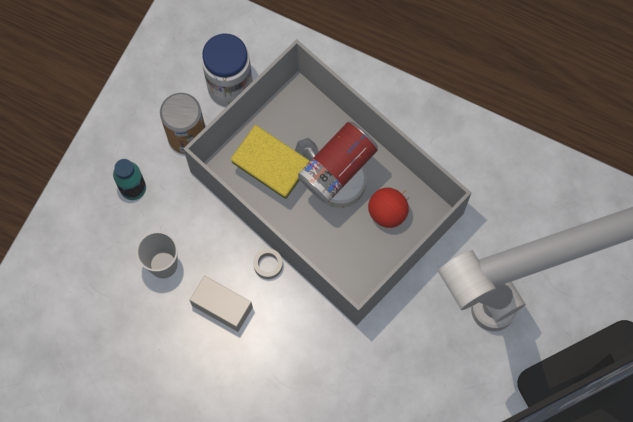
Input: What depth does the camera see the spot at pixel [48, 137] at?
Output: 2.97 m
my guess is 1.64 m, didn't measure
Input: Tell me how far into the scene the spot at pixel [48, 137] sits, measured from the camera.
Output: 2.97 m
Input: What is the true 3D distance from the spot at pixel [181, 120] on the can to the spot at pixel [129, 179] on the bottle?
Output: 0.13 m
